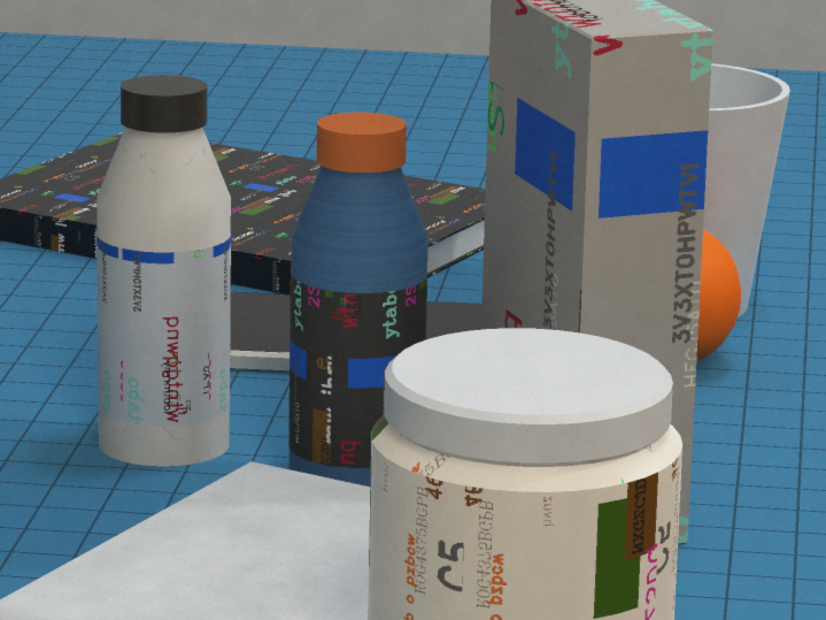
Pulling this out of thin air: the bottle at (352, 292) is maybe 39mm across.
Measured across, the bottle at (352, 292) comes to 46mm.
